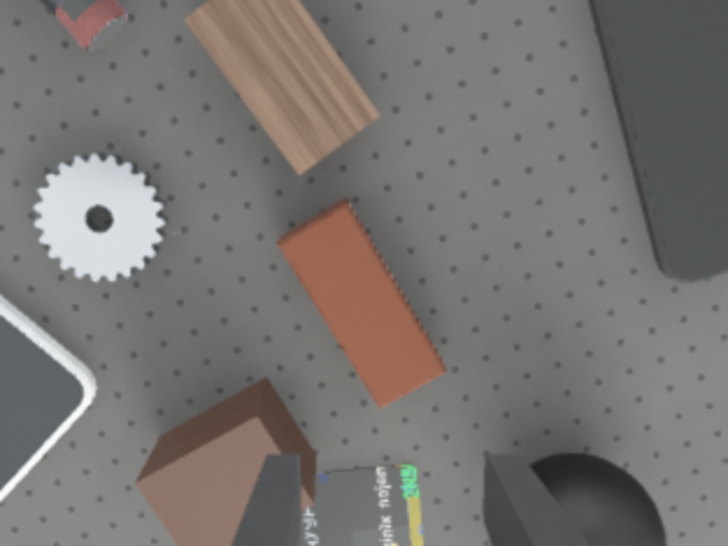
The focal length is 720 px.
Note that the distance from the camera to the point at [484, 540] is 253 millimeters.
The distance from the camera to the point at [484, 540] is 253 millimeters.
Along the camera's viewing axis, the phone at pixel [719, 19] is 211 millimeters out.
